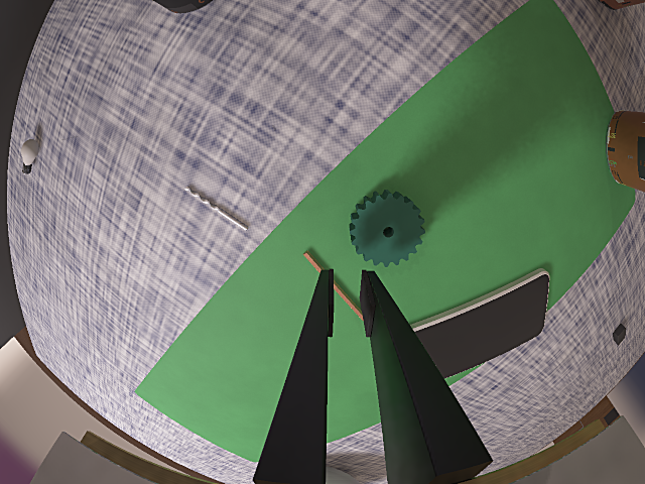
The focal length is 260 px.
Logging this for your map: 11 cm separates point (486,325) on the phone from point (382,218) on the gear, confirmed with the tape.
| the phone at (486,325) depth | 15 cm. |
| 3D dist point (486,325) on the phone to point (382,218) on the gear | 11 cm. |
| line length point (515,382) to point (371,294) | 23 cm. |
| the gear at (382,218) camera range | 12 cm. |
